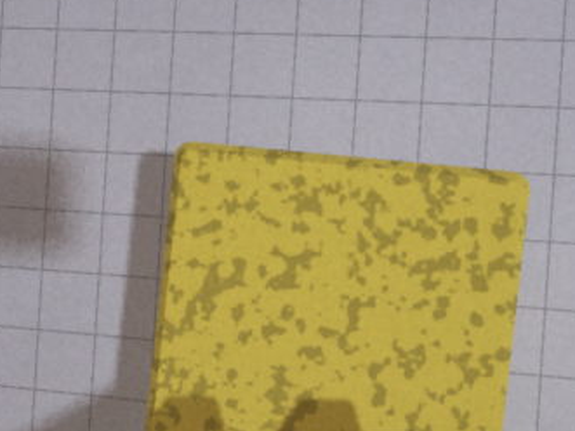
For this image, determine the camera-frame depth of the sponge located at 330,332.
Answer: Looks like 0.134 m.
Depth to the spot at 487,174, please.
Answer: I'd estimate 0.132 m.
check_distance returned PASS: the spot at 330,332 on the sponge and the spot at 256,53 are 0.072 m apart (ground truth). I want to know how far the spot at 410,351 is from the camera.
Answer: 0.137 m from the camera.
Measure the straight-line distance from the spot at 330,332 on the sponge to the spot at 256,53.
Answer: Straight line: 0.072 m.
